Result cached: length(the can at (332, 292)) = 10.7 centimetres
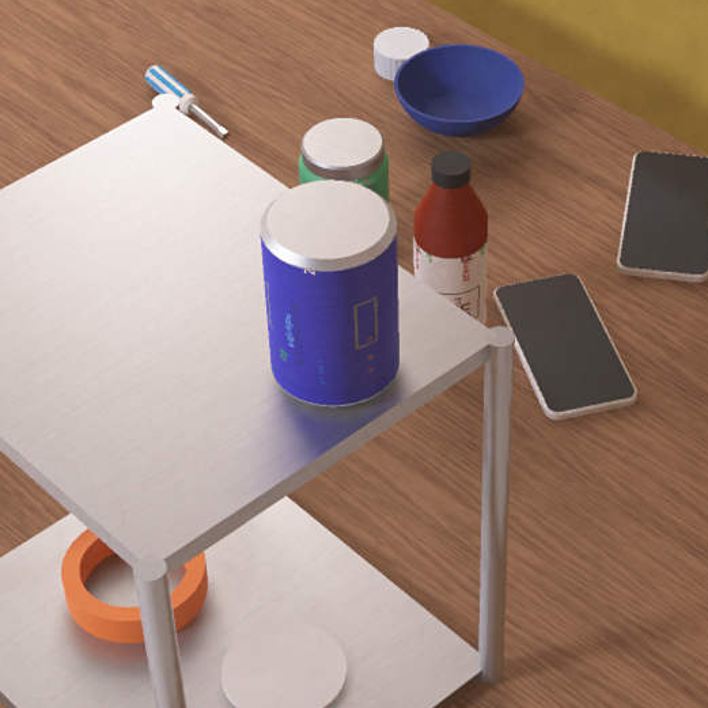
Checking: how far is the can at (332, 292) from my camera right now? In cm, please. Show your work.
Actual size ≈ 10.7 cm (your figure)
Endpoints: (326, 181), (335, 405)
Size in the image = √((335 − 326)² + (405 − 181)²) = 224 px
Focal length ≈ 2120 px
Depth = focal length × actual size / size in the image = 2120 × 10.7 / 224 = 101.3 cm
